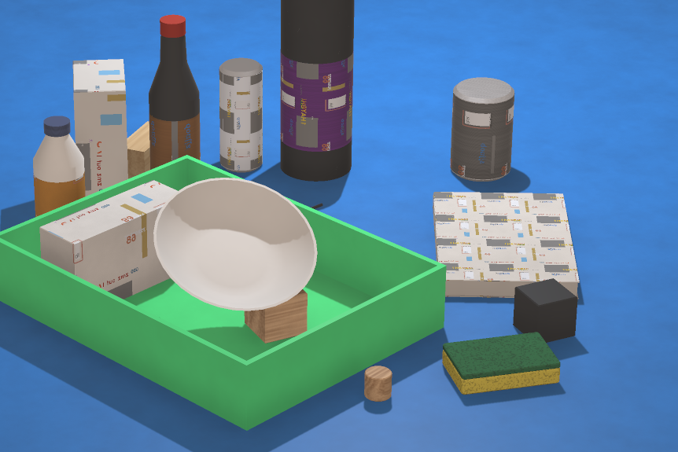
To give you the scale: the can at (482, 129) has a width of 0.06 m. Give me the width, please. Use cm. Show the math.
True span = 6.0 cm (from the question)
Answer: 6.0 cm
